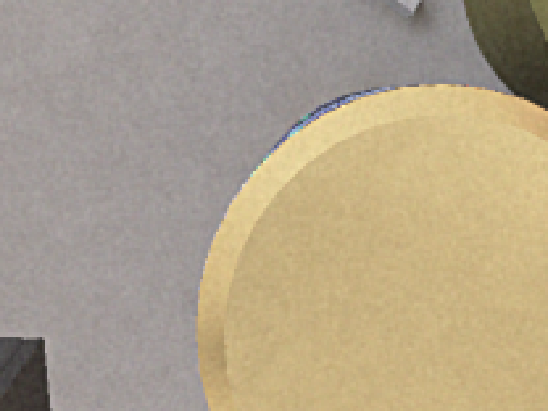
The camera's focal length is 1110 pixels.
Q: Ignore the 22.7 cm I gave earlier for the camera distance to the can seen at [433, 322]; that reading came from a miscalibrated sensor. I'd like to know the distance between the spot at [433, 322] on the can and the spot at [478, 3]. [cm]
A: Approx. 11.4 cm.
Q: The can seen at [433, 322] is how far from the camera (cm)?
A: Approx. 14.9 cm.
